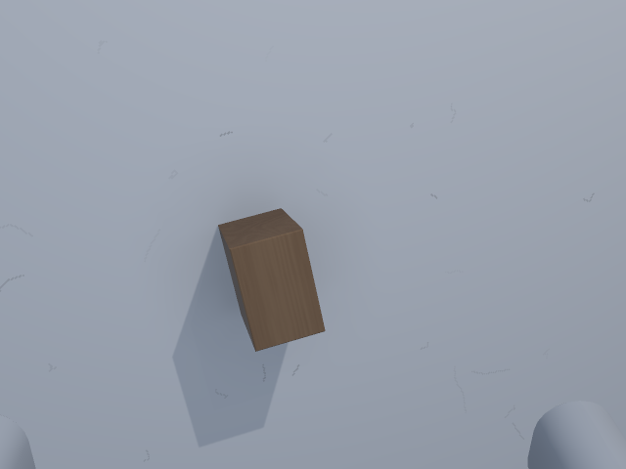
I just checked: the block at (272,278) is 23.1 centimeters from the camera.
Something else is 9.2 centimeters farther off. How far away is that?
32.3 centimeters
